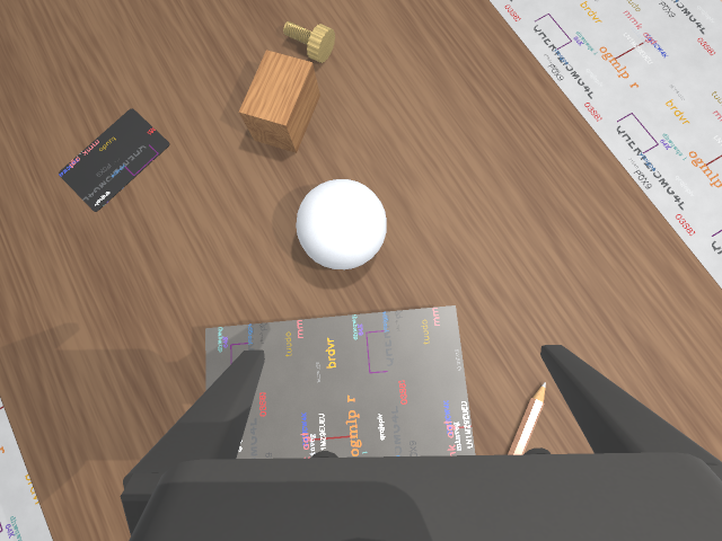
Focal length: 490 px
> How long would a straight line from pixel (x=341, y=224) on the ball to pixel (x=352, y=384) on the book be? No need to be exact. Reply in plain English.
About 11 cm apart.
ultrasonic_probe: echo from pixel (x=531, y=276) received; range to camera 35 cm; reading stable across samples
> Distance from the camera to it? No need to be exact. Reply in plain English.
You said it's 35 cm.
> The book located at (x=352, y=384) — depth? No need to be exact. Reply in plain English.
That's 31 cm.
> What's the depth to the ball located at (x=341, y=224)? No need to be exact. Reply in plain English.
The depth is 30 cm.
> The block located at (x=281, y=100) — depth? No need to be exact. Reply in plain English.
The camera is 35 cm from the block located at (x=281, y=100).
